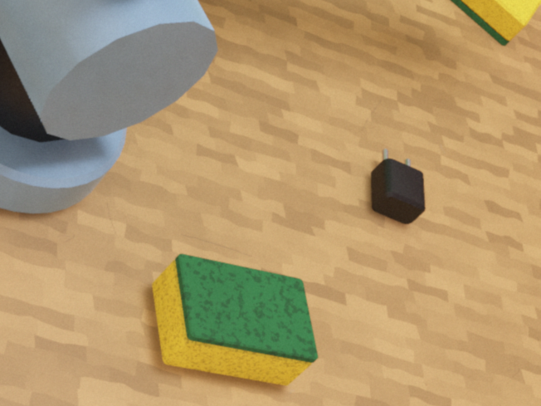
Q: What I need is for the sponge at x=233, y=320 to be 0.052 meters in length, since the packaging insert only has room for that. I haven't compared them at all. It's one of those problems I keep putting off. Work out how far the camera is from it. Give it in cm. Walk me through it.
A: Real size ≈ 9.6 cm
Opposite edges: (155, 305), (312, 333)
Size in pixels = √((312 − 155)² + (333 − 305)²) = 159 px
Focal length ≈ 1690 px
Distance = focal length × real size ÷ size in pixels = 1690 × 9.6 ÷ 159 = 102.0 cm
